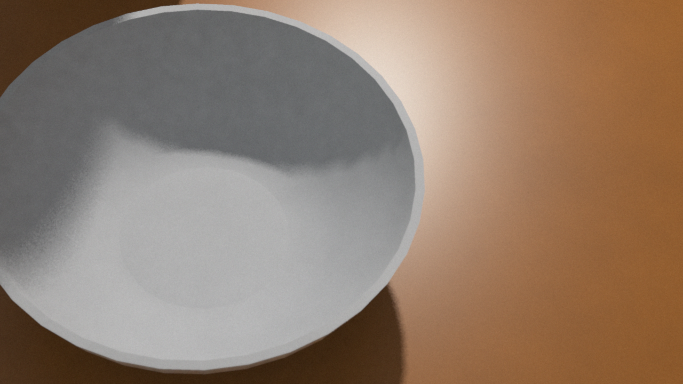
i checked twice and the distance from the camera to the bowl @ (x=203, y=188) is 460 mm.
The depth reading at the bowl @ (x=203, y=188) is 460 mm.
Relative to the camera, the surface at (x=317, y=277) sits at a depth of 434 mm.
